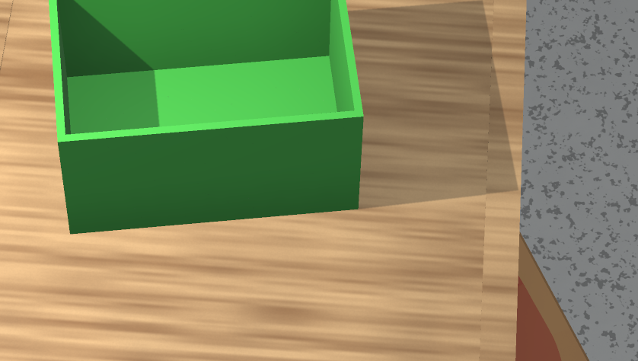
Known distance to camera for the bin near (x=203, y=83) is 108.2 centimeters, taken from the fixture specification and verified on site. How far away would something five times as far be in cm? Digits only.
541

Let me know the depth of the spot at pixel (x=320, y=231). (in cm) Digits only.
104.1

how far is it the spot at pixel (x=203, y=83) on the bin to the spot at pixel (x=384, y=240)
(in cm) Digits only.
11.8

